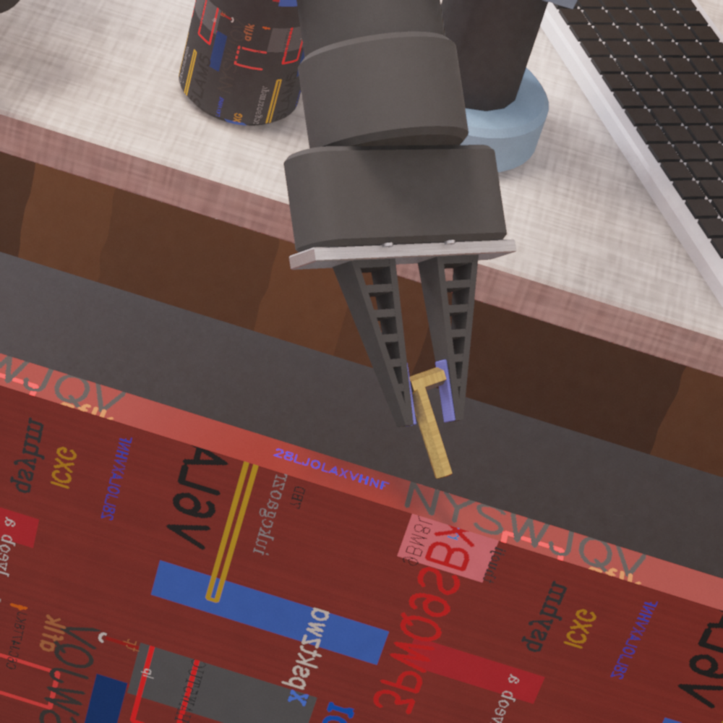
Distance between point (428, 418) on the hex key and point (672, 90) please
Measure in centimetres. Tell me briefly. The straight-line distance between point (428, 418) on the hex key and point (672, 90) is 61cm.
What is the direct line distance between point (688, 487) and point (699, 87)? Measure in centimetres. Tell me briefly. The 3D distance between point (688, 487) and point (699, 87) comes to 80cm.
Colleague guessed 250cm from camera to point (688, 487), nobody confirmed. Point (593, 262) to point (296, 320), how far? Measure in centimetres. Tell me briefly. The distance from point (593, 262) to point (296, 320) is 91cm.
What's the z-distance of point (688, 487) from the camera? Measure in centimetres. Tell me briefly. Point (688, 487) is at a depth of 230.4cm.
